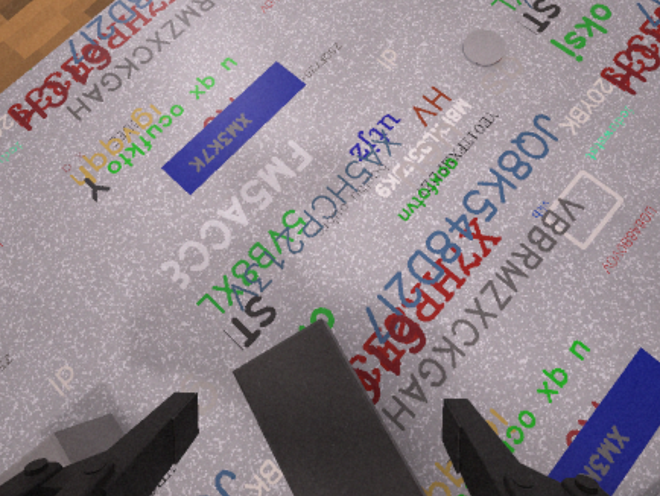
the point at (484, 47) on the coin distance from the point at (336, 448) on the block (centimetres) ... 23
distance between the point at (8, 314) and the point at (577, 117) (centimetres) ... 33
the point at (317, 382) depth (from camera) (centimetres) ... 13
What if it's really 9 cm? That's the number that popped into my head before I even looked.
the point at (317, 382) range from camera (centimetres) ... 13
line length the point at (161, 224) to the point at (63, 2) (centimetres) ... 147
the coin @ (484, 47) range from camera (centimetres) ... 21
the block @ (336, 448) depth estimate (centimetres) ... 12
